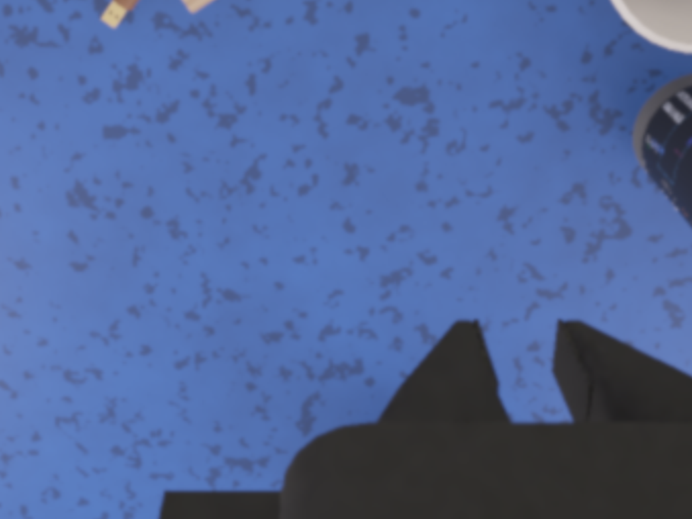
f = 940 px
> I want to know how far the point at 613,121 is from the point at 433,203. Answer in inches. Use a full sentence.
The 3D distance between the point at 613,121 and the point at 433,203 comes to 4.1 inches.
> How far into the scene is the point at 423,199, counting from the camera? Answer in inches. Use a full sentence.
The point at 423,199 has a depth from the camera of 20.5 inches.
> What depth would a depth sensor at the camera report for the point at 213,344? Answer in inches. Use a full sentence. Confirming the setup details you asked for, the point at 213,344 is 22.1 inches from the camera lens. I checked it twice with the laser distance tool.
The z-distance from the camera to the point at 213,344 is 22.1 inches.
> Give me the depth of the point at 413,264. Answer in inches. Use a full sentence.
In camera coordinates, the point at 413,264 has a depth of 21.2 inches.
